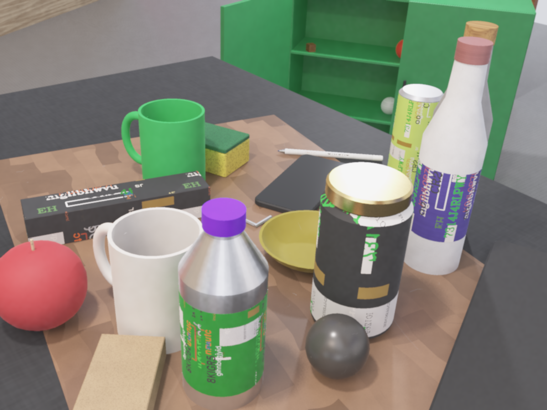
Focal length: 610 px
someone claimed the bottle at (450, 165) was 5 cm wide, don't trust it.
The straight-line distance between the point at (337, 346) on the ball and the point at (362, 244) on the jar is 8 cm.
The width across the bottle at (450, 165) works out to 6 cm.
